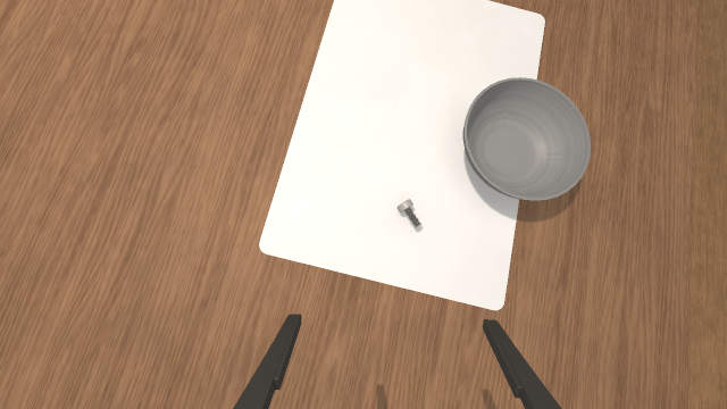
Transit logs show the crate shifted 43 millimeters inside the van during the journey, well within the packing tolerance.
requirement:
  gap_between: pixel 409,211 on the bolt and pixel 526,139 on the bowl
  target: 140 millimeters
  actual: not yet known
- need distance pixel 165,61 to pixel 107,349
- About 343 millimeters.
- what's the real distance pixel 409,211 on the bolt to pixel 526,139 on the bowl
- About 187 millimeters.
